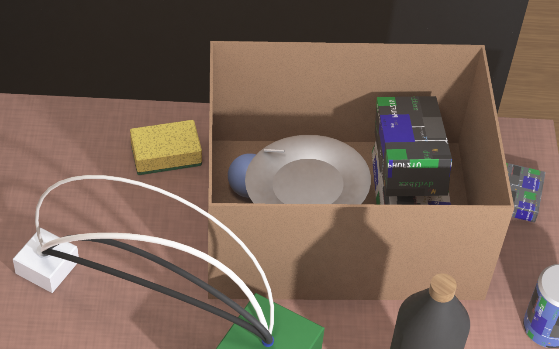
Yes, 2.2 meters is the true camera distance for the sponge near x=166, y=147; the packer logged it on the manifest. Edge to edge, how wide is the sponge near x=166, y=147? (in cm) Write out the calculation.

Distance = 220.0 cm (given)
Endpoints: (133, 152), (199, 142)
Apparent size = √((199 - 133)² + (152 - 142)²) = 67 px
Focal length ≈ 1240 px
True size = distance · apparent size / focal length = 220.0 · 67 / 1240 = 11.9 cm
